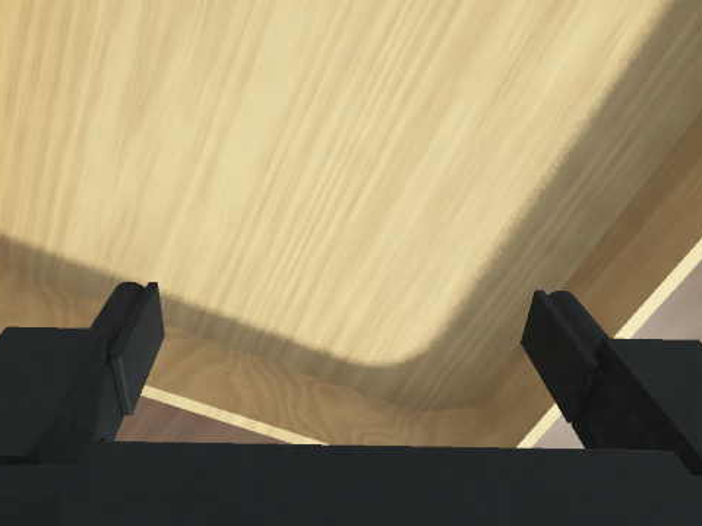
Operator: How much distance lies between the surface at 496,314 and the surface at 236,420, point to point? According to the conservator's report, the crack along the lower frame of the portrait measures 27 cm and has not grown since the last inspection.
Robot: 13.4 cm
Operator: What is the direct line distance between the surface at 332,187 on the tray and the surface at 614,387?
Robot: 14.6 cm
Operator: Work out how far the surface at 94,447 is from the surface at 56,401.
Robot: 2.5 cm
